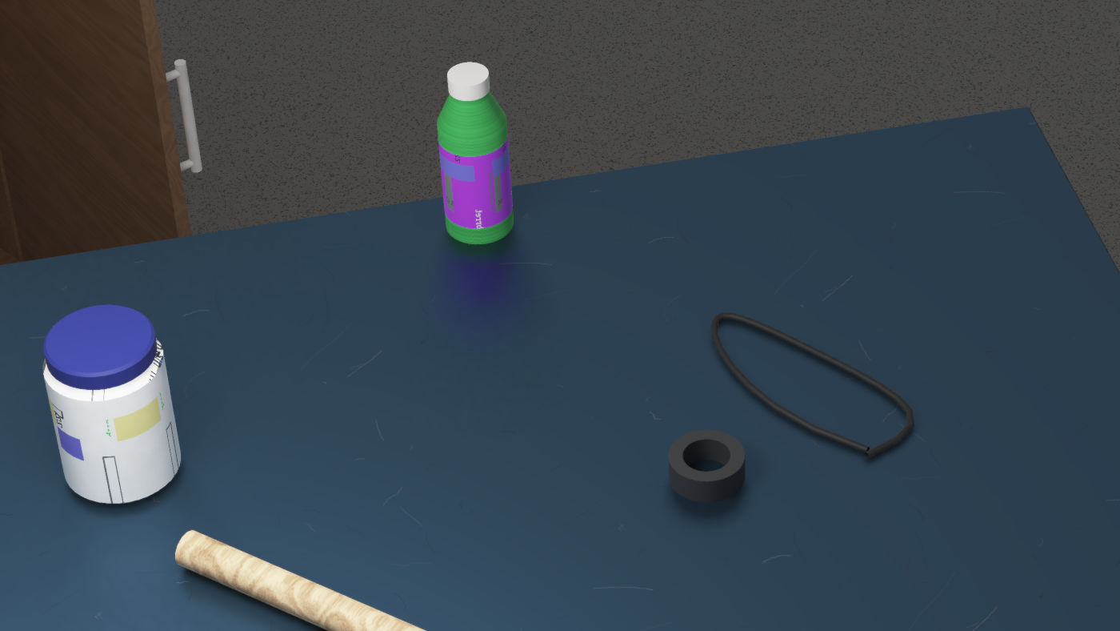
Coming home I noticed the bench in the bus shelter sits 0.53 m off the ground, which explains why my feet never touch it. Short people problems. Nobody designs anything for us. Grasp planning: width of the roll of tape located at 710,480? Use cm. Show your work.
Distance from the camera ≈ 196.5 cm
Edges: (669, 466), (744, 466)
Span in the image = 744 − 669 = 75 px
Focal length ≈ 2950 px
Physical span = distance from the camera × span in the image / focal length = 196.5 × 75 / 2950 = 5.0 cm
